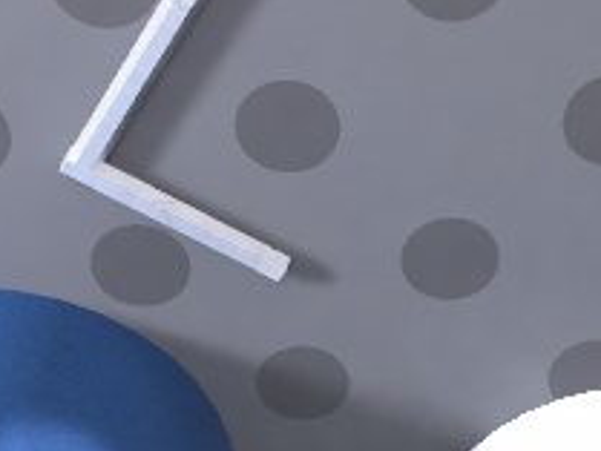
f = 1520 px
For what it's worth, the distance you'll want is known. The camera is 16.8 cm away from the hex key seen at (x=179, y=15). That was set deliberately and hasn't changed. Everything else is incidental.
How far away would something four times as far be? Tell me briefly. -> That would be 67.2 cm.
